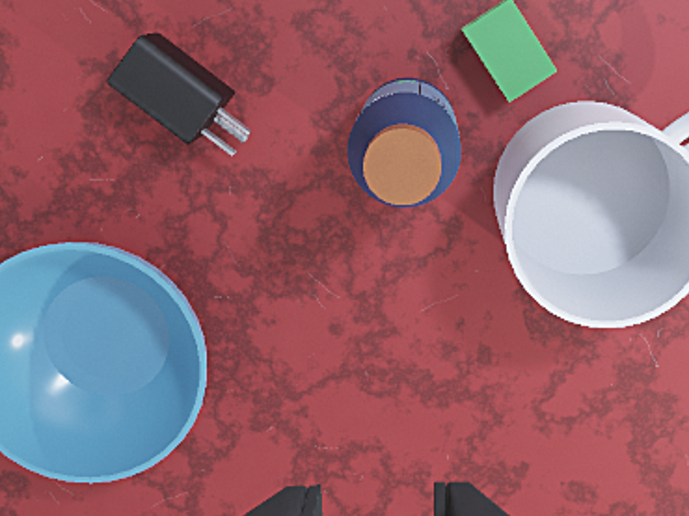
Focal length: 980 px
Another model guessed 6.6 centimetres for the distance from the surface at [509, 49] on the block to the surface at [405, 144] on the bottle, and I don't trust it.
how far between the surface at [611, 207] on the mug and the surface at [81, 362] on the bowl The Euclidean distance from the surface at [611, 207] on the mug to the surface at [81, 362] on the bowl measures 28.6 centimetres.
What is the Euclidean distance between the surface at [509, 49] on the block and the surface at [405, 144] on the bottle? From the surface at [509, 49] on the block to the surface at [405, 144] on the bottle it is 10.8 centimetres.
